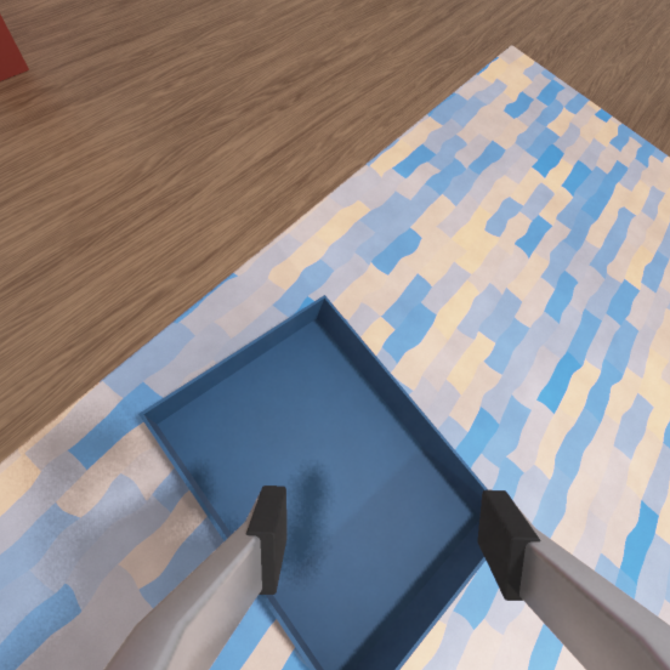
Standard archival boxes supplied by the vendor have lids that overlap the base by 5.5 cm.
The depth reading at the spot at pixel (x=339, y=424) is 32.6 cm.
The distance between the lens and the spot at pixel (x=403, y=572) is 29.3 cm.
